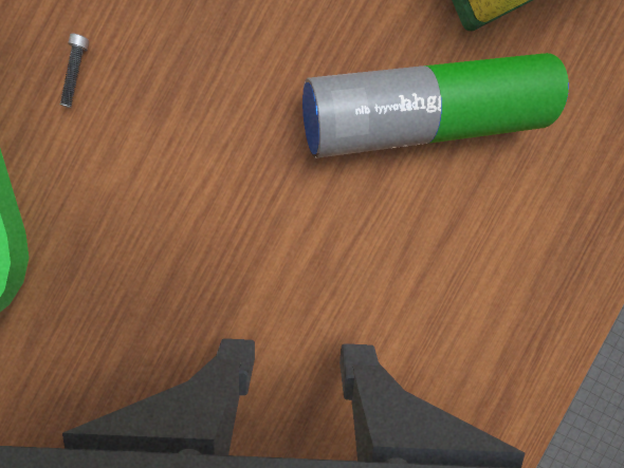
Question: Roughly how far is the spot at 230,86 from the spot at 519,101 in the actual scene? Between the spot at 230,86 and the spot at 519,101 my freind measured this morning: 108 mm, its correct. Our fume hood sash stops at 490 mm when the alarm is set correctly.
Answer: 108 mm

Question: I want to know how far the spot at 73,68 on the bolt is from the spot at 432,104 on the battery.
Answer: approximately 128 mm

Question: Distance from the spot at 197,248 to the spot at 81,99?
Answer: approximately 69 mm

